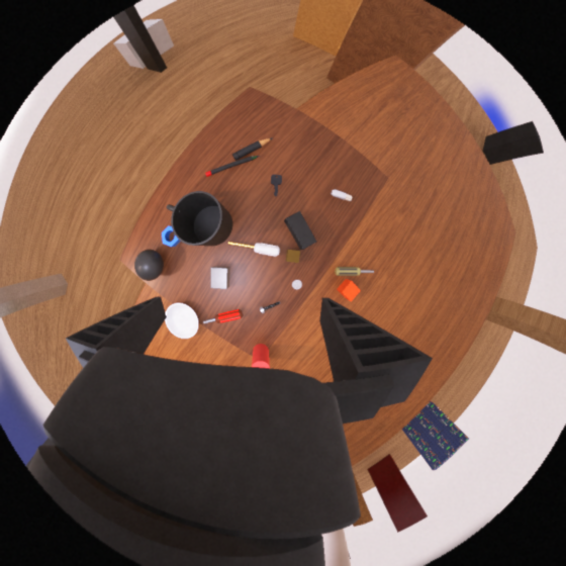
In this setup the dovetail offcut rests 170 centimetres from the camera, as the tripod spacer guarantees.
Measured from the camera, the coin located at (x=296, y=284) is 41.4 centimetres away.
